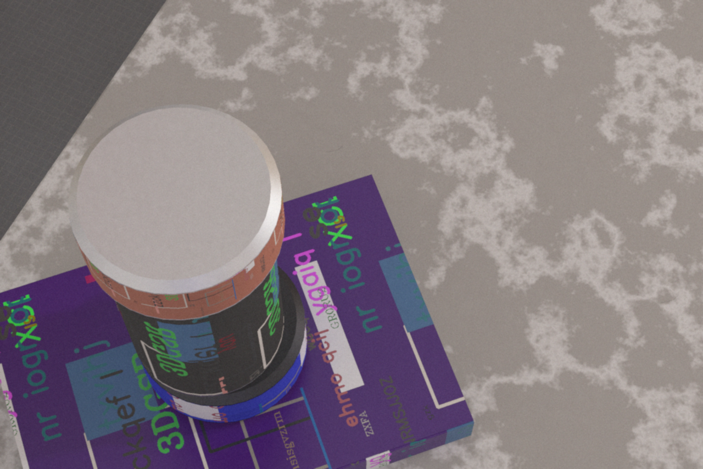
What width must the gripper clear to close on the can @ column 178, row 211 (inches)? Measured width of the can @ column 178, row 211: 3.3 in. 3.3 in.
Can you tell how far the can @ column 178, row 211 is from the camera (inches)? Approx. 21.2 in.
